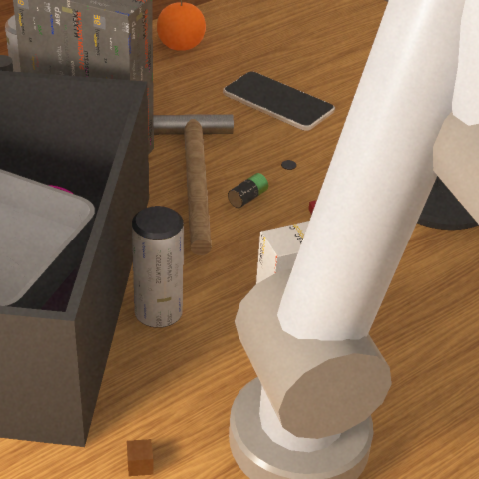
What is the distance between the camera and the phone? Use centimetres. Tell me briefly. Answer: Looks like 143.7 cm.
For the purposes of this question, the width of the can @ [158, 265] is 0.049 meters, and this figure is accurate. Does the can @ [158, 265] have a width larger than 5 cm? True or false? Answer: False.
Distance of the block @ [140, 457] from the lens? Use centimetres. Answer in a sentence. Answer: The depth is 89.4 cm.
